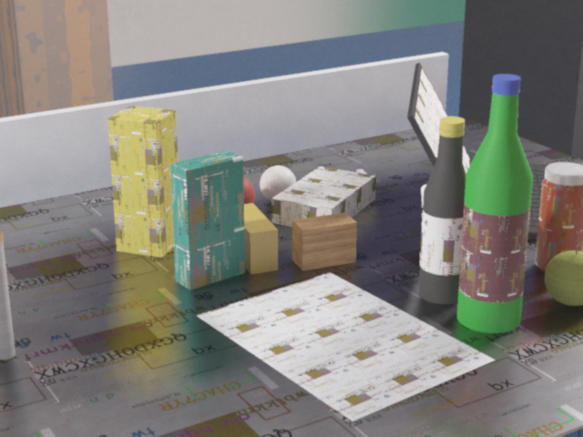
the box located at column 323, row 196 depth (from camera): 158 cm
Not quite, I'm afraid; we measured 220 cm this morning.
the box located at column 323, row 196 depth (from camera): 220 cm
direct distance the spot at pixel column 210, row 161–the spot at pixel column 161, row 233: 23 cm
